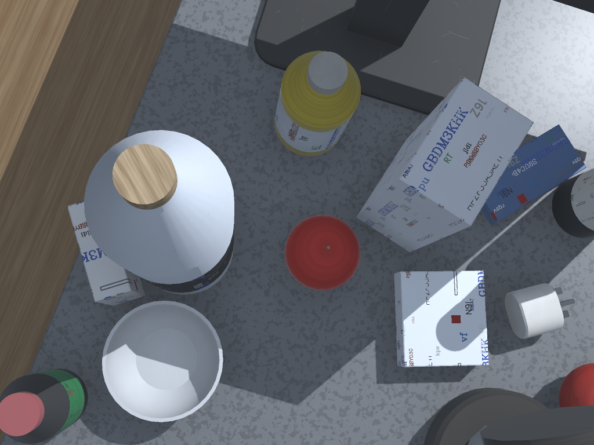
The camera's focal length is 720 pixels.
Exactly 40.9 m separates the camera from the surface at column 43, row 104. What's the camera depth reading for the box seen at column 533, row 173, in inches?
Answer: Its depth is about 26.5 in.
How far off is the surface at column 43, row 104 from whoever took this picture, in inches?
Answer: 40.9 m can't be right. It looks like about 40.9 in.
